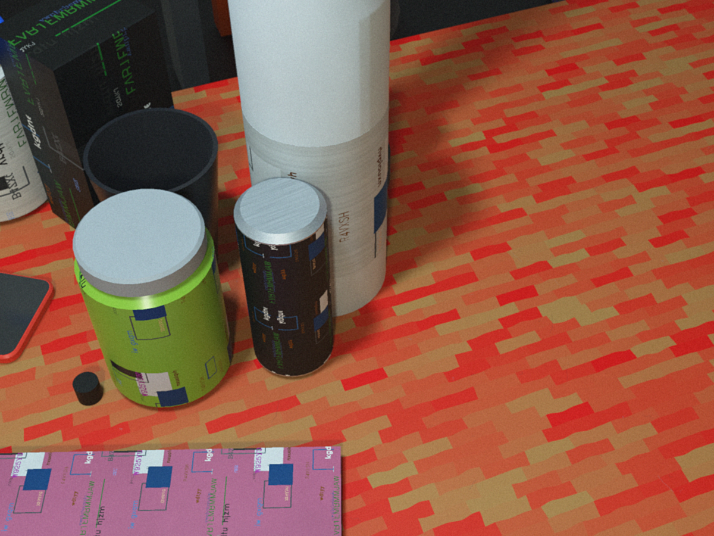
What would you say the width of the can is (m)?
0.051 meters
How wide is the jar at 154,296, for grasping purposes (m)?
0.078 meters
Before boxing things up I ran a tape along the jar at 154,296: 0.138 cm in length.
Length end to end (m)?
That 0.138 cm doesn't fit this picture. I'd estimate 0.138 meters.
